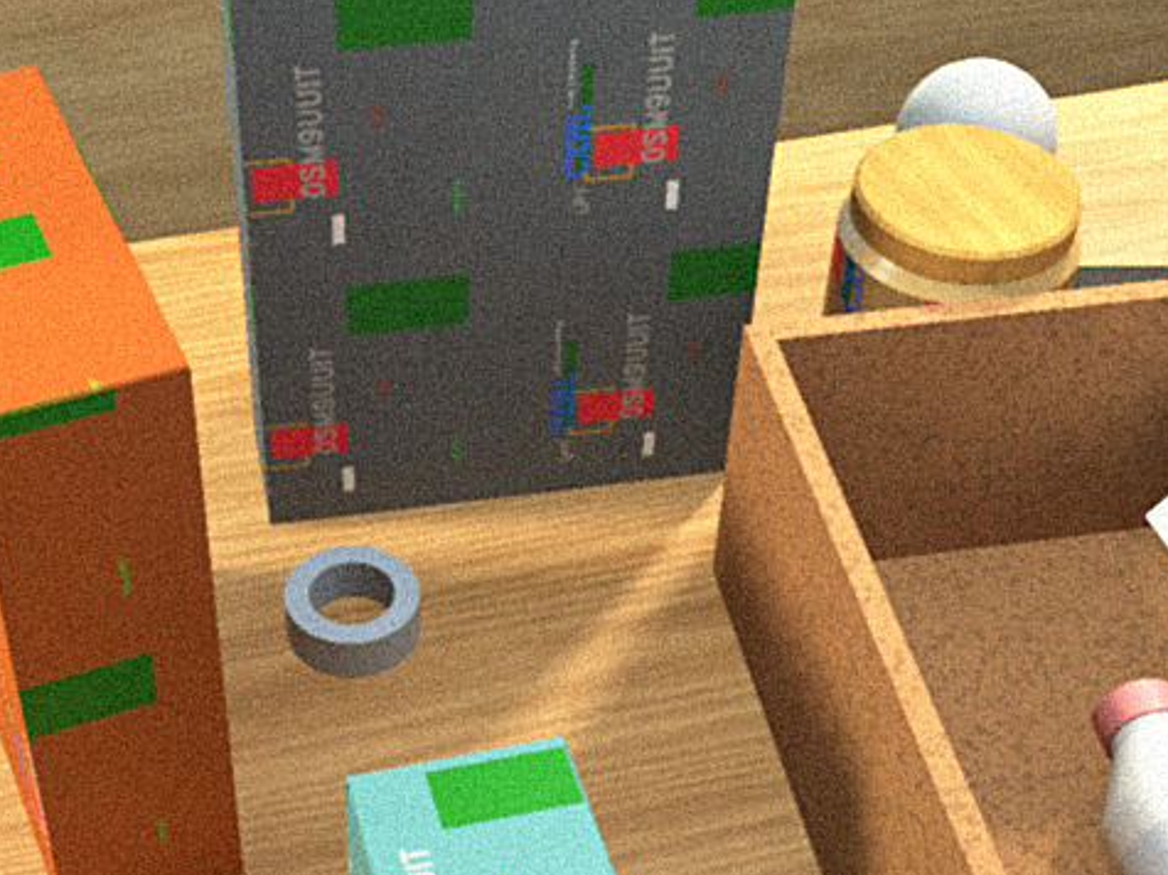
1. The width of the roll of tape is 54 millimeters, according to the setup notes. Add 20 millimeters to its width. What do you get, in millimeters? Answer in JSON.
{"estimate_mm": 74}
